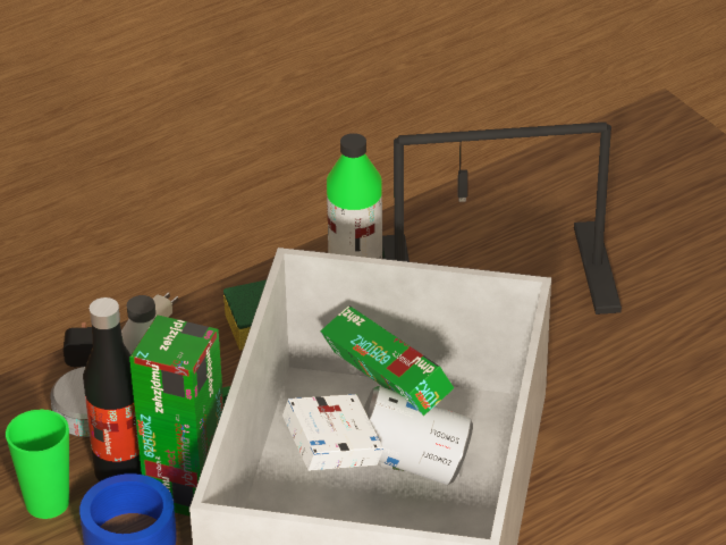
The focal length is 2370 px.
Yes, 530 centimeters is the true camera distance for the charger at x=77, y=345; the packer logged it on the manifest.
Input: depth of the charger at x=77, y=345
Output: 530 centimeters
